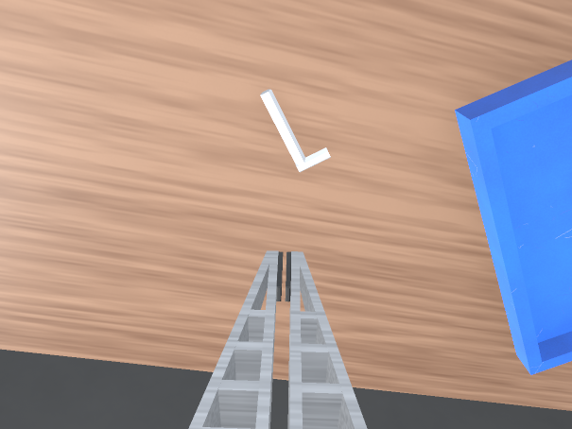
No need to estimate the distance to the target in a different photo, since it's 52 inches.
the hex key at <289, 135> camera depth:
8 inches
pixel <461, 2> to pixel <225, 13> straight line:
4 inches
